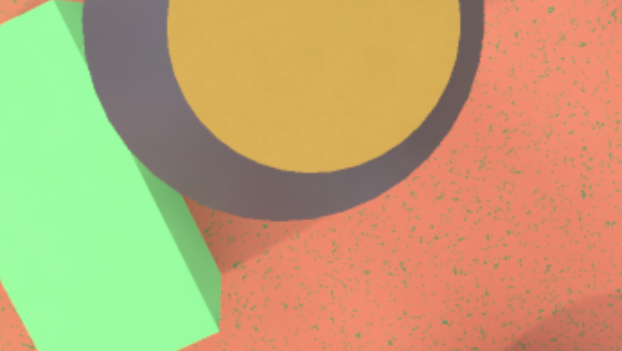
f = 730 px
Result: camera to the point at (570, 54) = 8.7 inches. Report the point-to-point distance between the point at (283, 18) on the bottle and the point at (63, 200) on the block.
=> roughly 4.6 inches
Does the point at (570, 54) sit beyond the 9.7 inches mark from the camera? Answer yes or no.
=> no
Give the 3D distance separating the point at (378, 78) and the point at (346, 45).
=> roughly 0.2 inches
